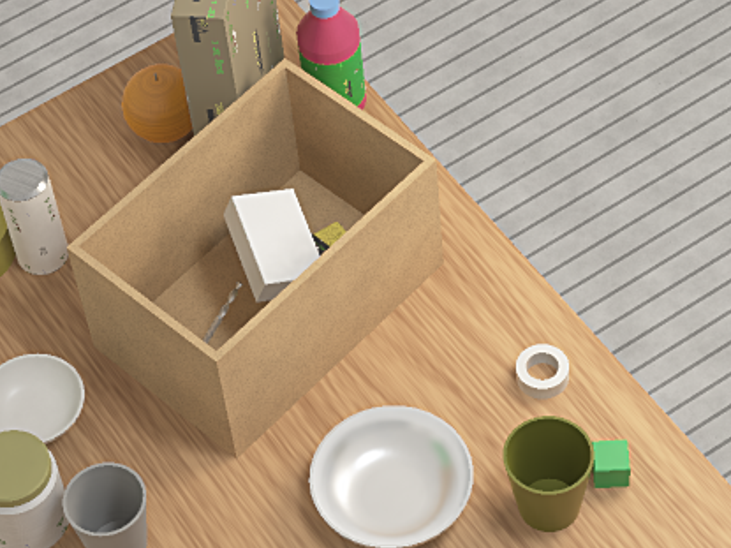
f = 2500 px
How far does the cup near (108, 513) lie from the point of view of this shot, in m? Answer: 2.36 m
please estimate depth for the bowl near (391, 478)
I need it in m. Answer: 2.38 m
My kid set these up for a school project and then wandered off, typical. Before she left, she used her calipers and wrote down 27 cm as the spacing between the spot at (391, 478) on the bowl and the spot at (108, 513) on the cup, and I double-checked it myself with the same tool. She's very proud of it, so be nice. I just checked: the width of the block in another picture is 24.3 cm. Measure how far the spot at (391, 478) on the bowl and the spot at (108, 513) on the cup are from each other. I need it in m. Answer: 0.27 m
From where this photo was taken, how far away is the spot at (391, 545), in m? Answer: 2.3 m
